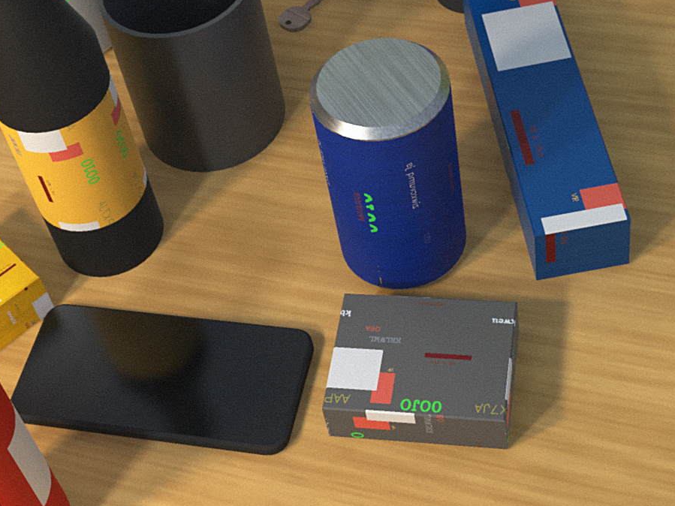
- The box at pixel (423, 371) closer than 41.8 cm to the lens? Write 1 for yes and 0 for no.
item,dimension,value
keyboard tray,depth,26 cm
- 0
